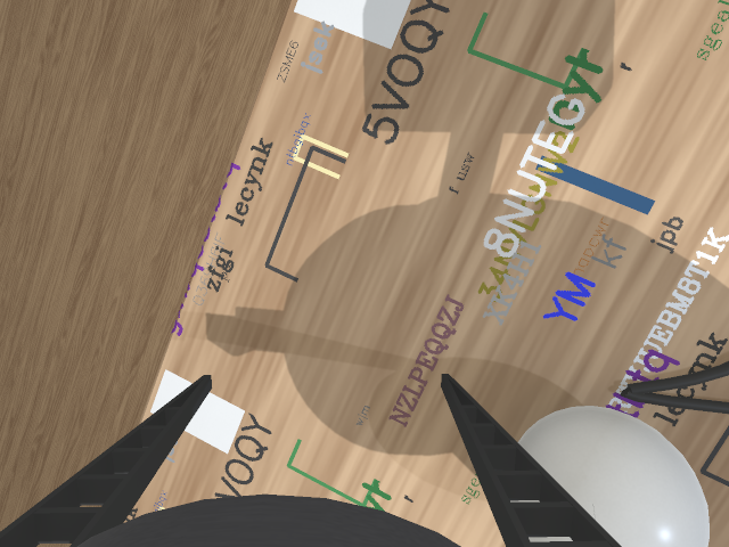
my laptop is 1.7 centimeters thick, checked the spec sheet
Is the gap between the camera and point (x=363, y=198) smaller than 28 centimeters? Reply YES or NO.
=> YES
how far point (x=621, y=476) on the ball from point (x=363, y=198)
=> 12.3 centimeters
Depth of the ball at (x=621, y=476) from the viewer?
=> 12.2 centimeters
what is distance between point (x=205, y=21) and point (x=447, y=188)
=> 115.1 centimeters
